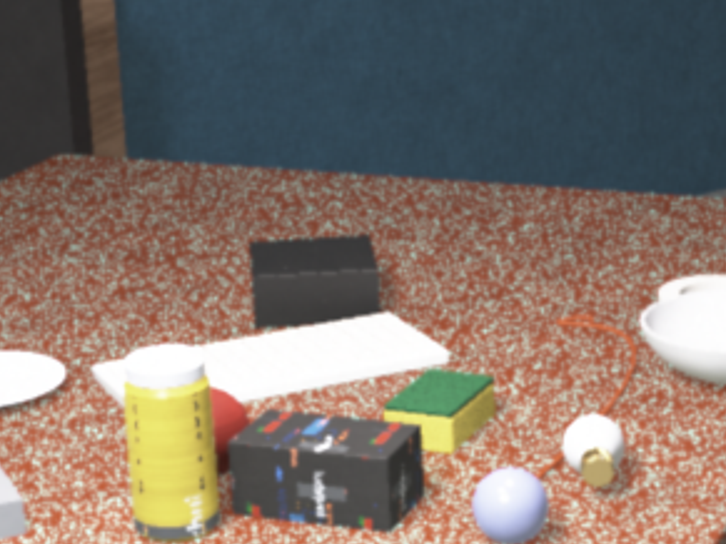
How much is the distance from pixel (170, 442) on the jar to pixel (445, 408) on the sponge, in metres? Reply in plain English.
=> The 3D distance between pixel (170, 442) on the jar and pixel (445, 408) on the sponge comes to 0.28 meters.
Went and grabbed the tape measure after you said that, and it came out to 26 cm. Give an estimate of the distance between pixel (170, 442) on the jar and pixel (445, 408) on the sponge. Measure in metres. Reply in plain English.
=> The vector from pixel (170, 442) on the jar to pixel (445, 408) on the sponge has a length of 0.26 meters.
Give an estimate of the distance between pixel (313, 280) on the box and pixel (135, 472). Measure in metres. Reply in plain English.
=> The direct distance between pixel (313, 280) on the box and pixel (135, 472) works out to 0.49 meters.
